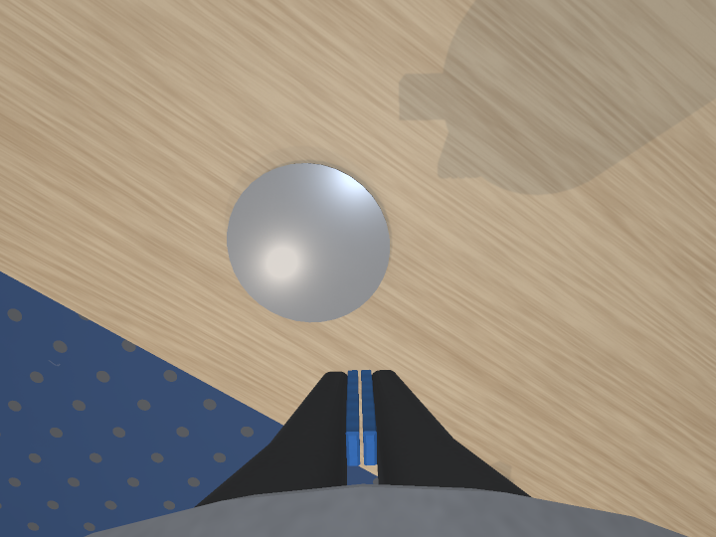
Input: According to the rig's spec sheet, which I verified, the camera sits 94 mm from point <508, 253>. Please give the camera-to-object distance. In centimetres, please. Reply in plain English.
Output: The range from the camera to point <508, 253> is 9.4cm.
